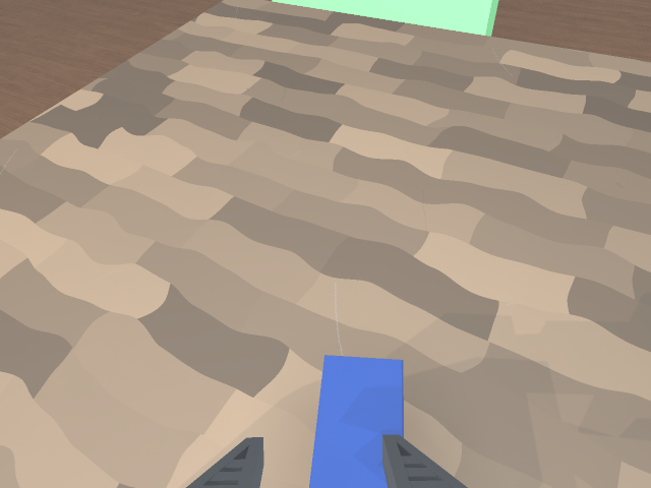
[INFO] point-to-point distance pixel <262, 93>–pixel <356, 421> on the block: 0.28 metres
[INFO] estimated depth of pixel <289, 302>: 0.22 metres
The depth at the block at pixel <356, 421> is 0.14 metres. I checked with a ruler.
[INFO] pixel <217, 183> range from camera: 0.28 metres
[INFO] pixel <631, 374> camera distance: 0.18 metres
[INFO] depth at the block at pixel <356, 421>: 0.14 metres
